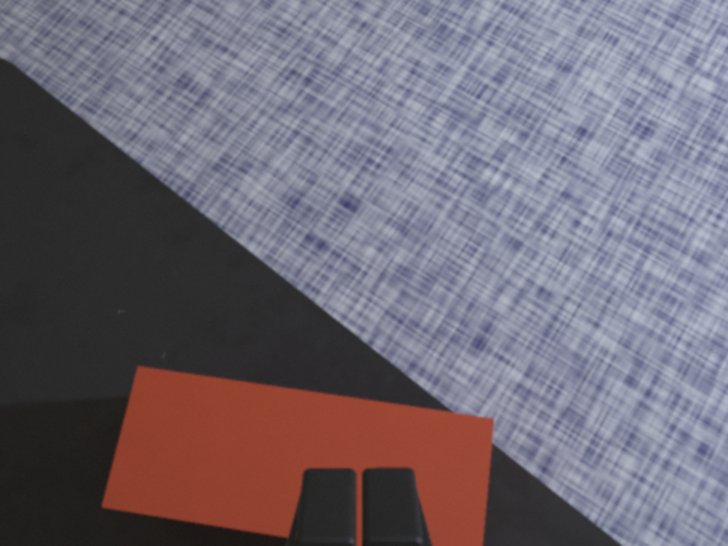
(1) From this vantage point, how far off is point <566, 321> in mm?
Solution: 289
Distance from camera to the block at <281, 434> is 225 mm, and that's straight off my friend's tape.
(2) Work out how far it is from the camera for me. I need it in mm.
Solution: 225
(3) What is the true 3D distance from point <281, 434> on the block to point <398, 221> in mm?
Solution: 115
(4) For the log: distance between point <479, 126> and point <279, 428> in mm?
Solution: 166
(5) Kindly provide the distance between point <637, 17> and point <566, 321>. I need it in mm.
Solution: 153
